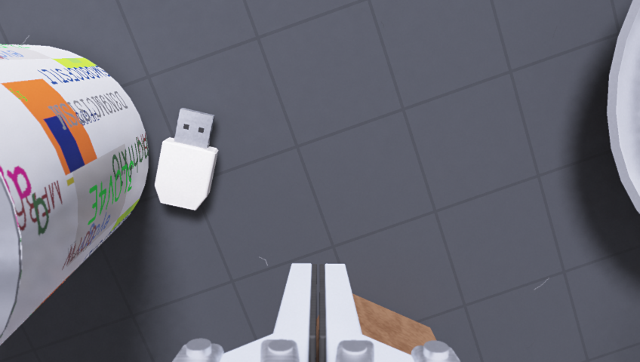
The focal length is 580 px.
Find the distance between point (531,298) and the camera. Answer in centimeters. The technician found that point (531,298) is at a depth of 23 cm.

23 cm

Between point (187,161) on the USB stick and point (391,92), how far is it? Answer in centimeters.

7.6 cm

